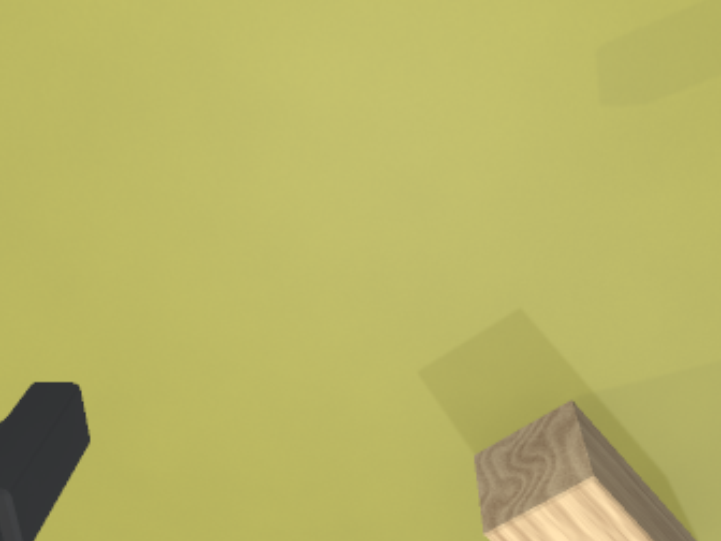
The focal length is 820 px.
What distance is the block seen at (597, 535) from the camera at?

15.4 centimeters

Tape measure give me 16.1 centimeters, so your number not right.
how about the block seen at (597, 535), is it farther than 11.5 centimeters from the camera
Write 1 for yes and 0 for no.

1

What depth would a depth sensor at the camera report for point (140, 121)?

14.3 centimeters

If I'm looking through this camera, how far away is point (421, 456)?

18.2 centimeters

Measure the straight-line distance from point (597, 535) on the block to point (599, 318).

4.2 centimeters

